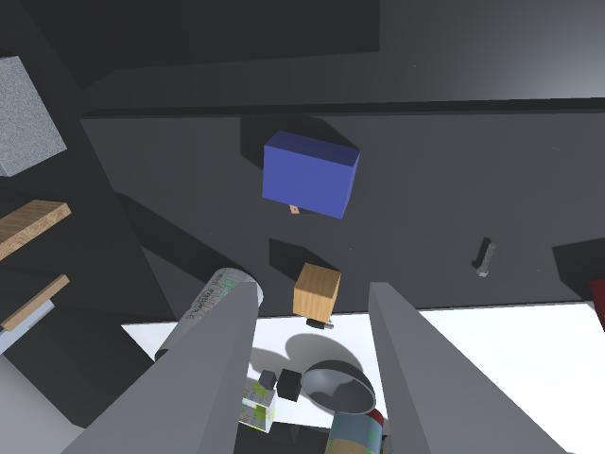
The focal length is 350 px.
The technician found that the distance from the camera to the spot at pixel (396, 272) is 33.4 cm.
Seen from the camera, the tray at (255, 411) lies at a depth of 60.2 cm.
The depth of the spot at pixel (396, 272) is 33.4 cm.
